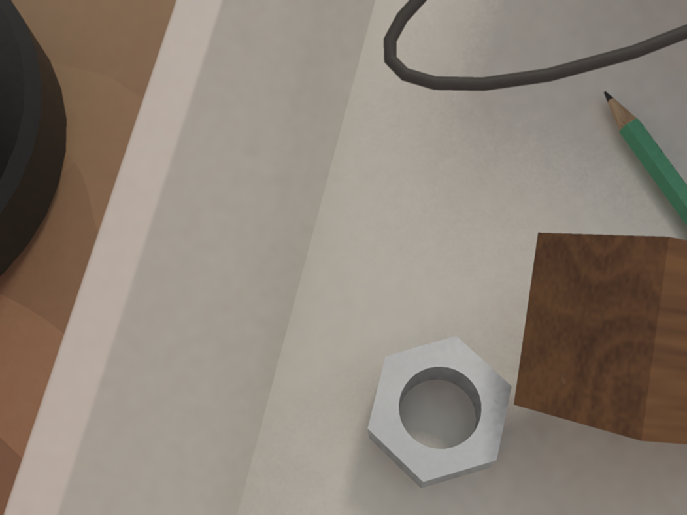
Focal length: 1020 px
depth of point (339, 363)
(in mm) It's roughly 326 mm from the lens.
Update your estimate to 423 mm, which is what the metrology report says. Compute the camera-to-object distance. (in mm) 423 mm, going by the figure you gave.
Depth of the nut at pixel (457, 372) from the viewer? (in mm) 396 mm from the camera.
